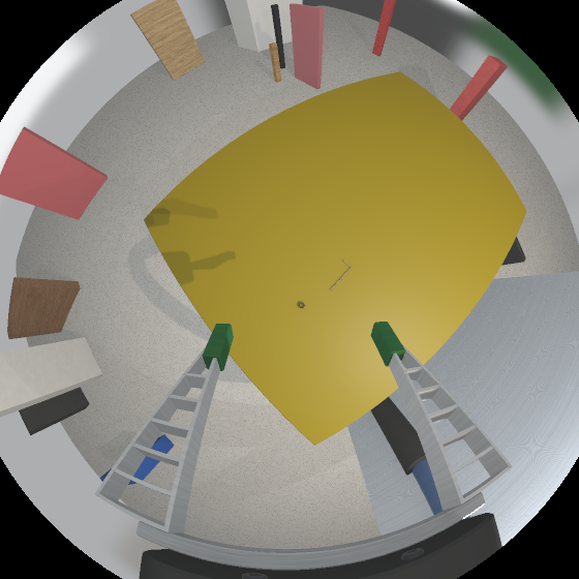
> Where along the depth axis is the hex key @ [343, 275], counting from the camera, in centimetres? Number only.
34.6
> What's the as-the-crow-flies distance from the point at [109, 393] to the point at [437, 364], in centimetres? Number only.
246.6
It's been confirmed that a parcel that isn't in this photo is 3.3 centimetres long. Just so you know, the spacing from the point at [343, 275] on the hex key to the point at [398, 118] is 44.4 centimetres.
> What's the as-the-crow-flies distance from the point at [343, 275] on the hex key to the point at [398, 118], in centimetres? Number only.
44.4
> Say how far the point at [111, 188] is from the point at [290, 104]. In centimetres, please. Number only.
179.5
